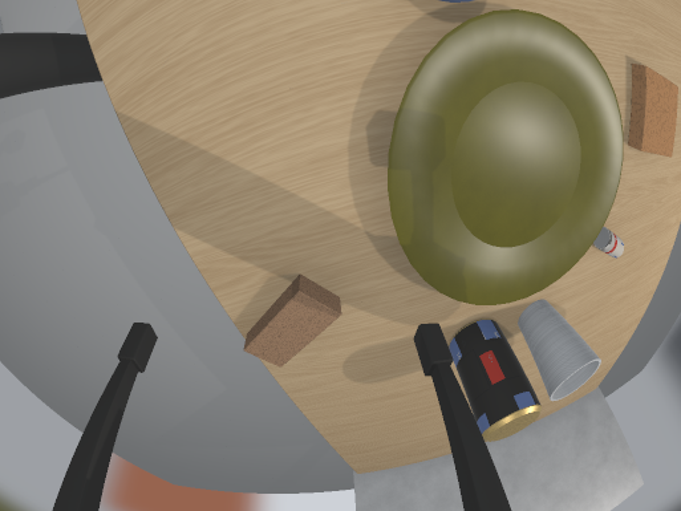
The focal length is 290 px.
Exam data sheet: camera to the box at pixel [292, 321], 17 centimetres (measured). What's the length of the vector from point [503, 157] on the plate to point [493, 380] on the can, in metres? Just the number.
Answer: 0.141
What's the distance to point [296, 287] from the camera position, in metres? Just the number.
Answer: 0.164
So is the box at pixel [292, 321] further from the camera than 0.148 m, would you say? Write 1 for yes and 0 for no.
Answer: 1
